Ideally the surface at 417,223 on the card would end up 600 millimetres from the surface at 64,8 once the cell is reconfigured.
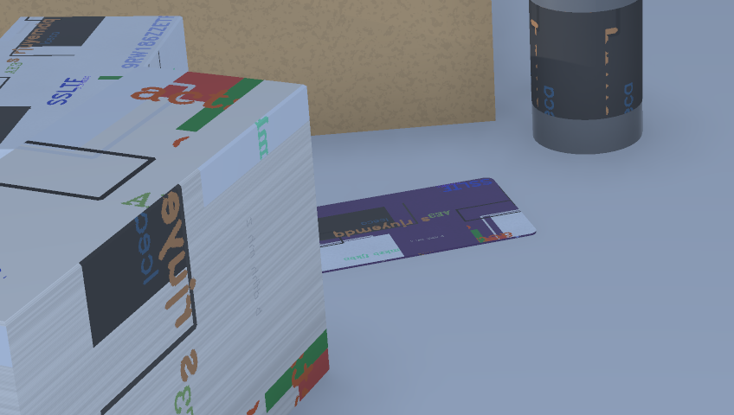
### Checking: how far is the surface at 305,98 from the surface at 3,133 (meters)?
~0.108 m

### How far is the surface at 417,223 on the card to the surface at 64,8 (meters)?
~0.174 m

